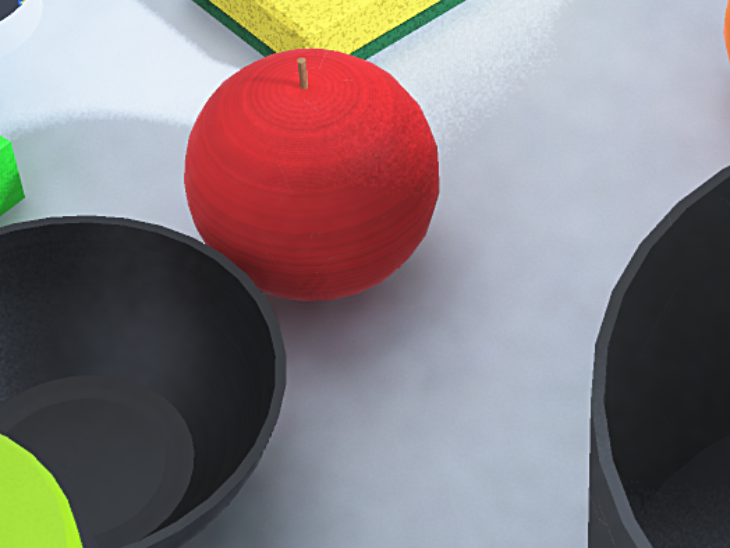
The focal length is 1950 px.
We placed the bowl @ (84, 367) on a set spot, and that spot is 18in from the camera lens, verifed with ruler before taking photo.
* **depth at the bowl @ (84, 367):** 18in
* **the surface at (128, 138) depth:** 20.3in
